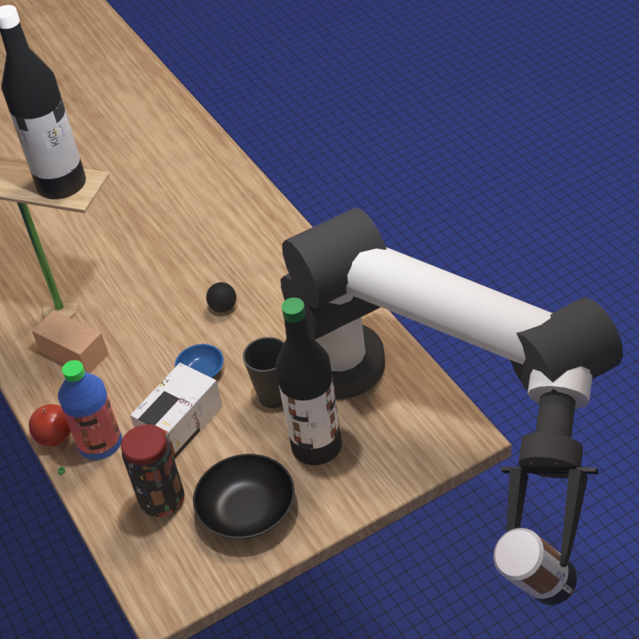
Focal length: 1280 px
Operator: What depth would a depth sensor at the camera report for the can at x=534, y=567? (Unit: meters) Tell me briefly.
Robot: Approximately 1.55 metres.
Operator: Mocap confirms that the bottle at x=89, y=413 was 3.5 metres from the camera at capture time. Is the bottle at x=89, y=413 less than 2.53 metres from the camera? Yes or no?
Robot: No
